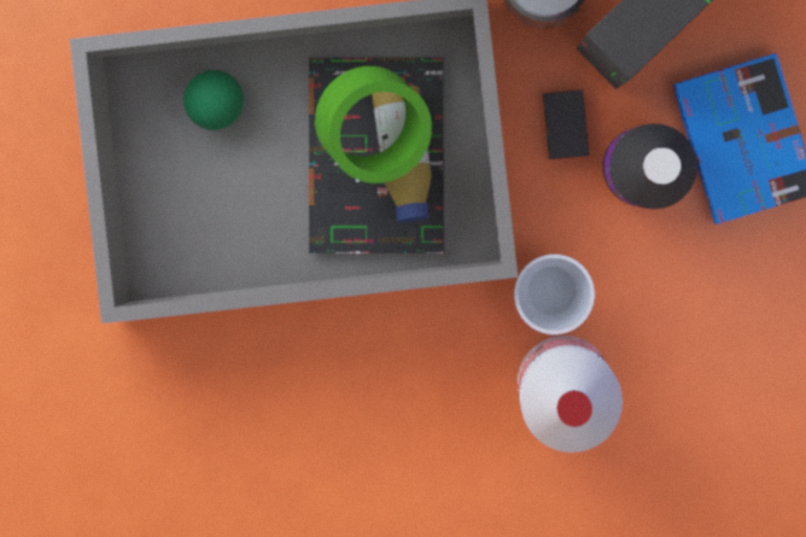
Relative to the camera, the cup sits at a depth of 269 cm.
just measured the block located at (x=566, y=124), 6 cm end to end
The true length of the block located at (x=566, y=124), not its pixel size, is 6 cm.
